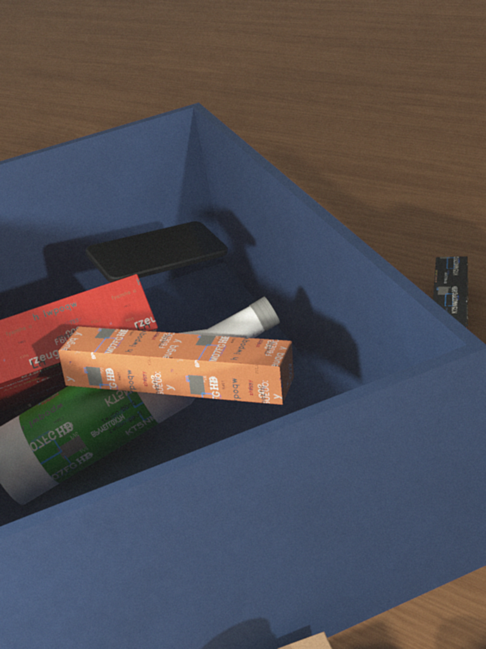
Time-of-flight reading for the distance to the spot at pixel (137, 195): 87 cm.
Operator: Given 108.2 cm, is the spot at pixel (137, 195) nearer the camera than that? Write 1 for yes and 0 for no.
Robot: 1
